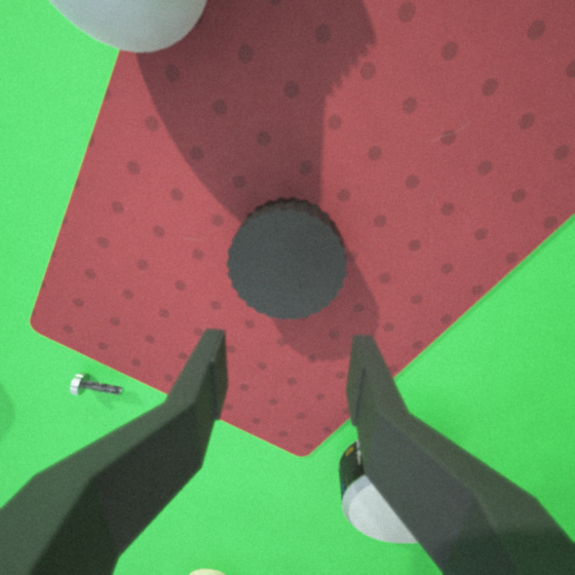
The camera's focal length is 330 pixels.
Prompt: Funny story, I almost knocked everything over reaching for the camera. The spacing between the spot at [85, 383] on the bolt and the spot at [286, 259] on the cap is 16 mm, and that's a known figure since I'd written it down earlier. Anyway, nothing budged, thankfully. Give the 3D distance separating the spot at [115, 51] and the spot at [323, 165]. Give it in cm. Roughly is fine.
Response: 10 cm

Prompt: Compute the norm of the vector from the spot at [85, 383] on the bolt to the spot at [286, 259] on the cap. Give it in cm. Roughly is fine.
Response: 16 mm can't be right. It looks like about 16 cm.

